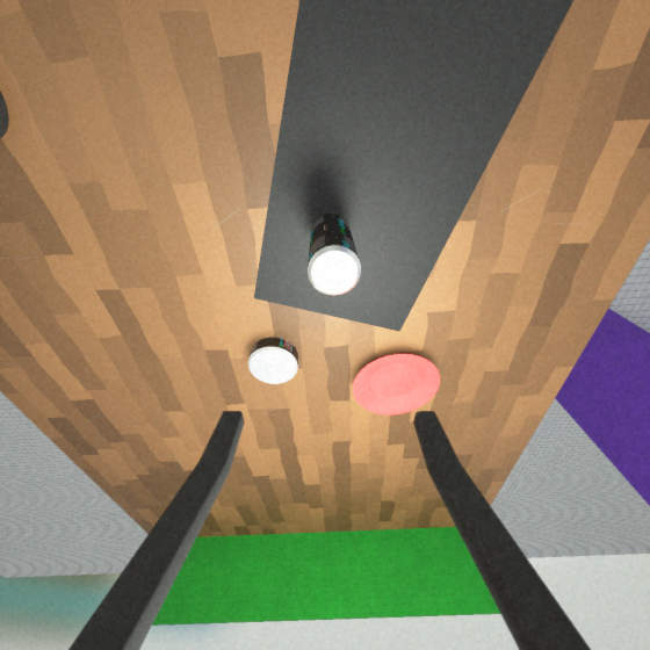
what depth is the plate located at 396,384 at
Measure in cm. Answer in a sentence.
The depth of the plate located at 396,384 is 55.1 cm.
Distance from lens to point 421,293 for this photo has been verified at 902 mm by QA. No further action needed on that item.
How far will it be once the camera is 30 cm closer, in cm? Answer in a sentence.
It works out to 60.2 cm.
